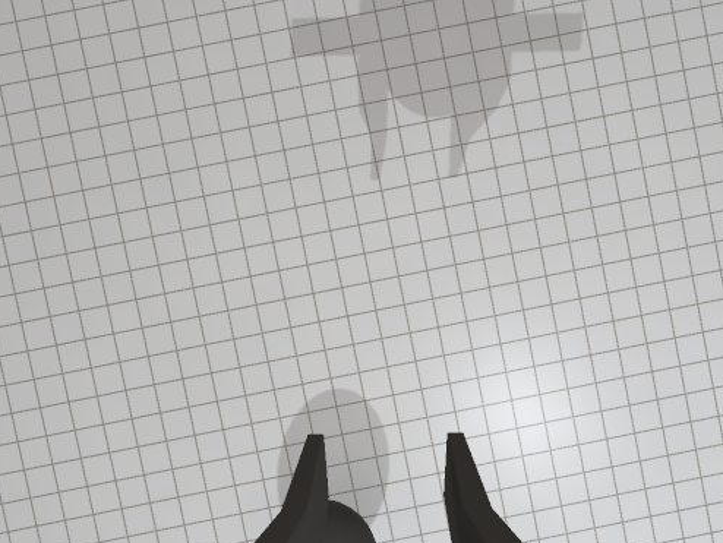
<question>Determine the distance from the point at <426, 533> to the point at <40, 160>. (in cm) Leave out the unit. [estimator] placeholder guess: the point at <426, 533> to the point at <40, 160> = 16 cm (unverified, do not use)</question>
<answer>27.6</answer>
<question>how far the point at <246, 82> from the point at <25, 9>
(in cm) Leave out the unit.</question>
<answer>11.7</answer>
